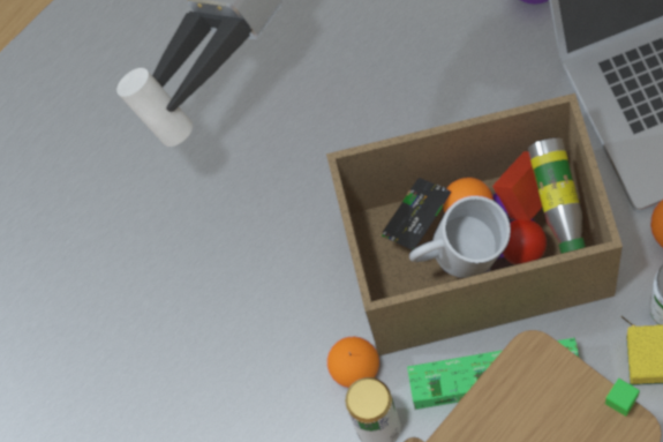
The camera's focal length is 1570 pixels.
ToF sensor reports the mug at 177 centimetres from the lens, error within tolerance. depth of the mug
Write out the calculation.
Depth ~ 177.0 cm (as stated)
No estimate is needed, so the answer is 177.0 cm.
